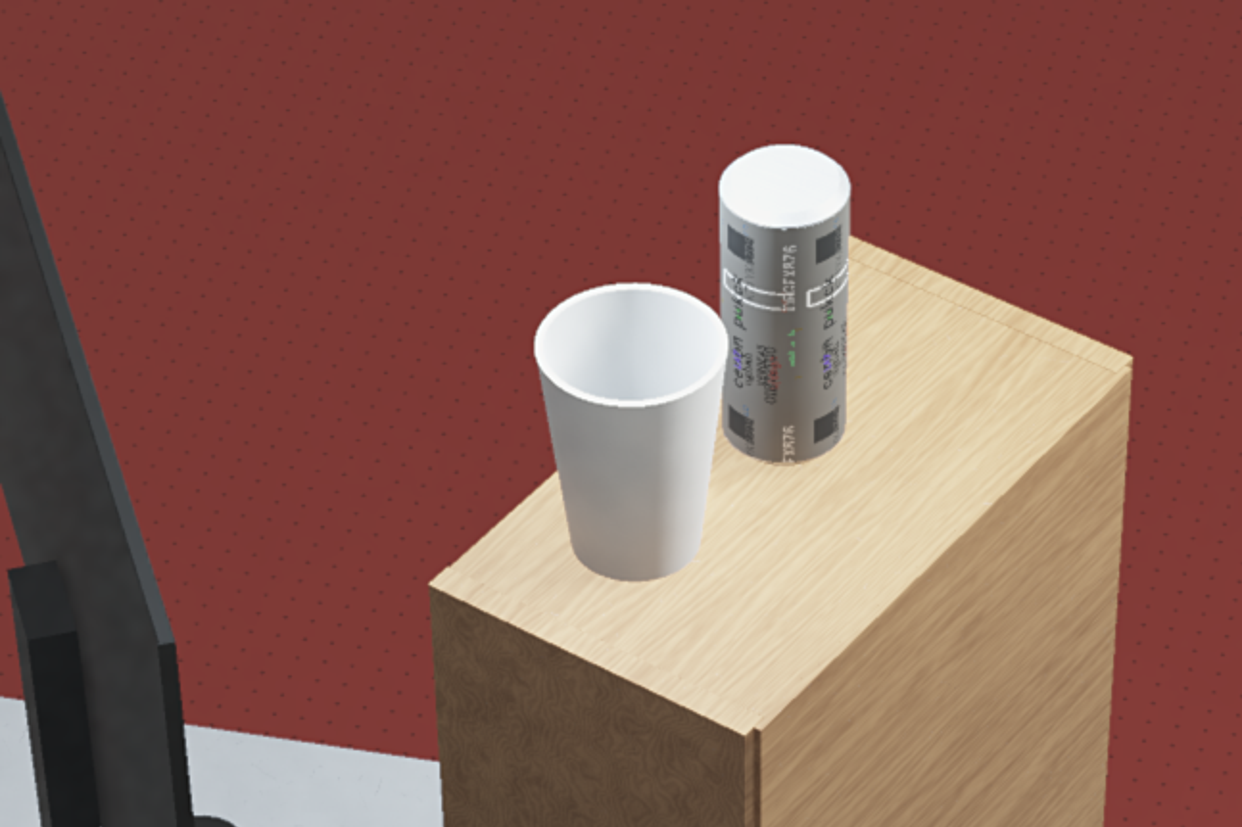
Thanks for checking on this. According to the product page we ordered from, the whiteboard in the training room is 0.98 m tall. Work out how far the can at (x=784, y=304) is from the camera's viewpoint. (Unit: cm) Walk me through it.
Real size ≈ 5.3 cm
Opposite edges: (720, 306), (847, 306)
Size in the image = 847 − 720 = 127 px
Focal length ≈ 5420 px
Distance = focal length × real size ÷ size in the image = 5420 × 5.3 ÷ 127 = 226.2 cm
